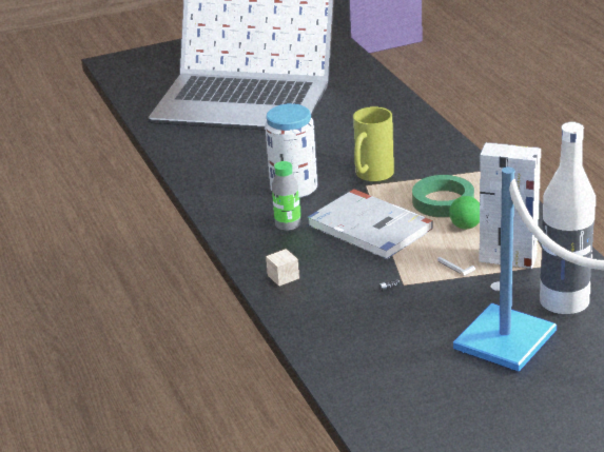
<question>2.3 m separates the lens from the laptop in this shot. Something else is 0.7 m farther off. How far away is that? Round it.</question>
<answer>3 m</answer>
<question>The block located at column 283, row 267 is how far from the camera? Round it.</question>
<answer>approx. 1.8 m</answer>
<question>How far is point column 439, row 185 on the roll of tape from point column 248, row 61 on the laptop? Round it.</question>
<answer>approx. 0.5 m</answer>
